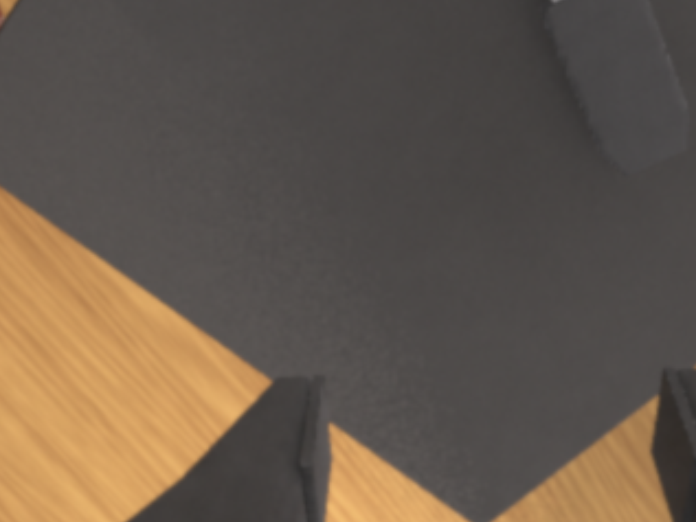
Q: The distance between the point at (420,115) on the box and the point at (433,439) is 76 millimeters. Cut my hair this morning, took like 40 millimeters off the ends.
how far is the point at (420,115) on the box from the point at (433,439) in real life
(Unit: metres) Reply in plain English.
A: The 3D distance between the point at (420,115) on the box and the point at (433,439) comes to 0.076 m.
